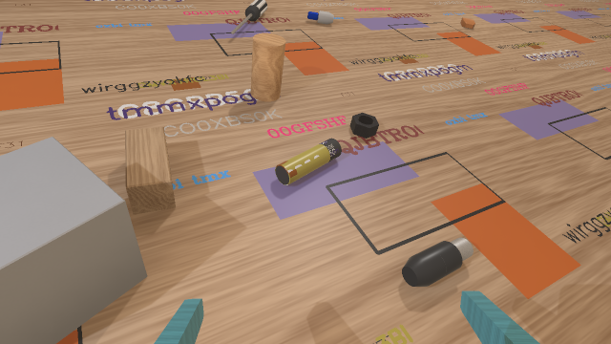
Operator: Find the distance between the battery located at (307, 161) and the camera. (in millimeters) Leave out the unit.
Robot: 223
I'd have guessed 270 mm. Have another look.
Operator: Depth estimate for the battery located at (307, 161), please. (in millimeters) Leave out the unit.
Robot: 223
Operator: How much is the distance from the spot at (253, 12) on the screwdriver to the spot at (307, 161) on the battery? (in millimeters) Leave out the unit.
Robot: 276
